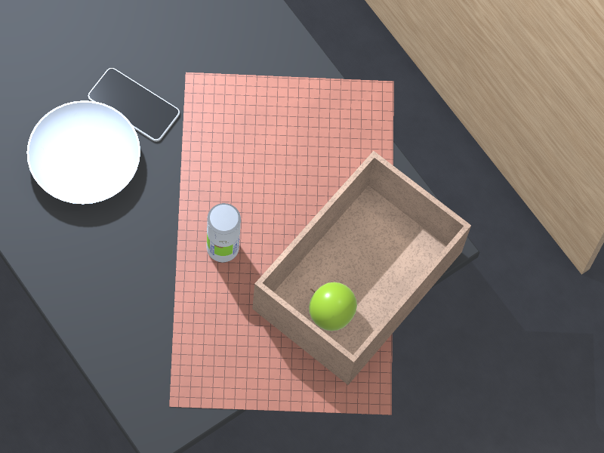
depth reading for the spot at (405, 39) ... 13.5 feet
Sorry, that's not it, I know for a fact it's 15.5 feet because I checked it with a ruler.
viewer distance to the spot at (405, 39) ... 15.5 feet
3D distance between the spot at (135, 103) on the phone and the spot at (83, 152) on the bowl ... 0.5 feet
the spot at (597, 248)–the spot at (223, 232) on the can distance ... 3.7 feet
